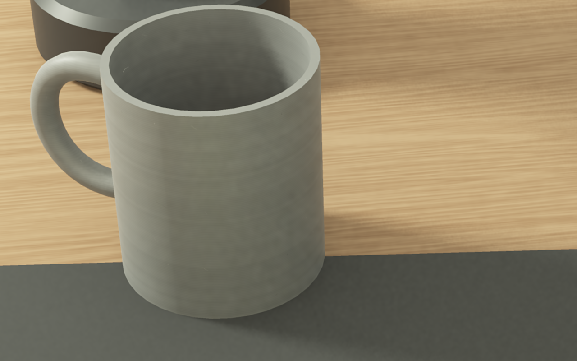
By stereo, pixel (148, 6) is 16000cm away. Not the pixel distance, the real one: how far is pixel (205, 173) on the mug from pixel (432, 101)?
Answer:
Around 17cm.
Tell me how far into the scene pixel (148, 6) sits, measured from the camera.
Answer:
Roughly 62.8cm. The 16000cm figure must have the wrong number or unit.
